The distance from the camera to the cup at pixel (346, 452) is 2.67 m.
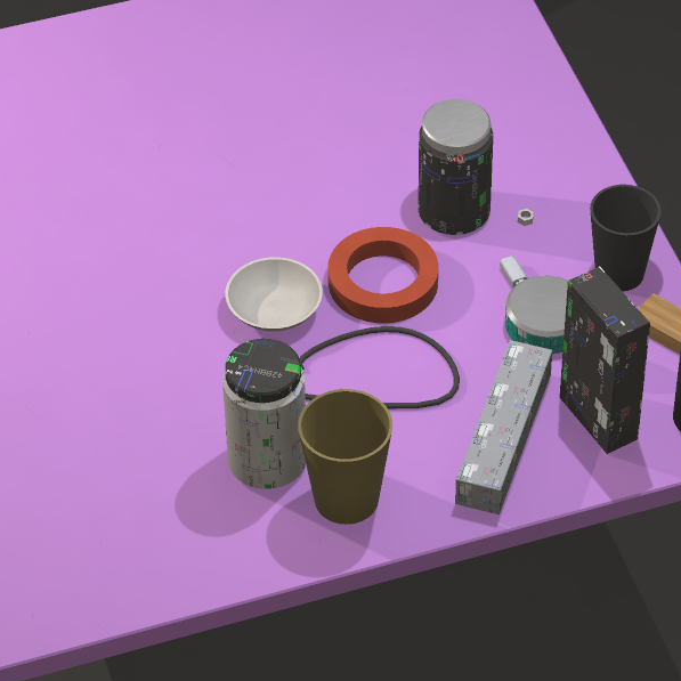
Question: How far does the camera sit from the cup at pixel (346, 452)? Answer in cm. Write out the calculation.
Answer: Distance = 267.0 cm (as stated)
There's nothing to calculate: the depth is 267.0 cm.
